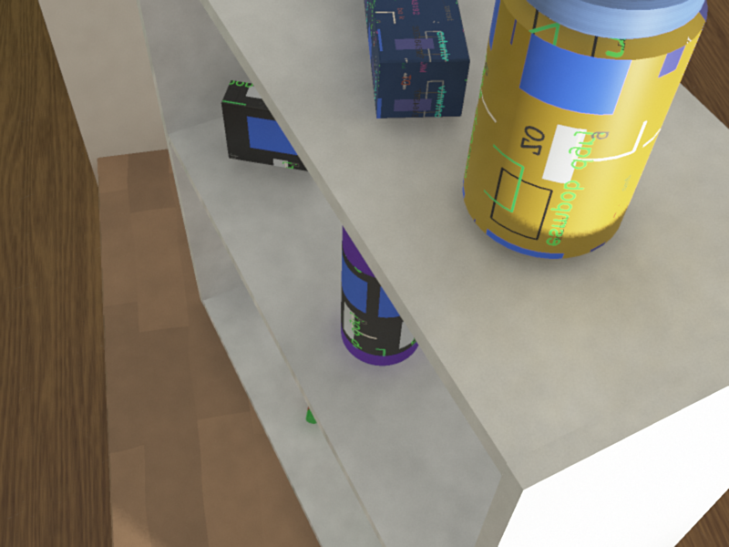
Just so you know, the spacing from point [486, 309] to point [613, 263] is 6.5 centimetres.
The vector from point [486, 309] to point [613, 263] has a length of 6.5 centimetres.
